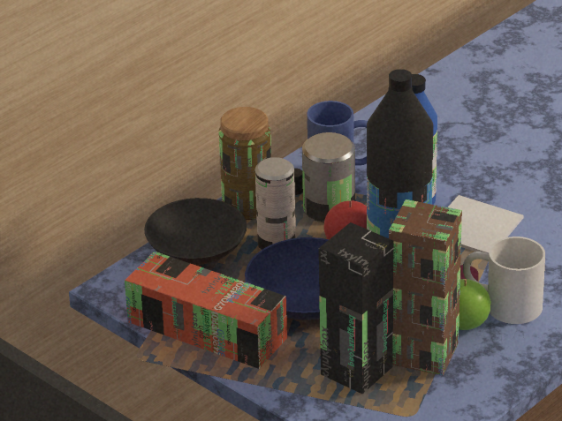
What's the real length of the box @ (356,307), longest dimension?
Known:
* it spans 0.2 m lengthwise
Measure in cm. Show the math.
True span ~ 20.0 cm, as given
Answer: 20.0 cm
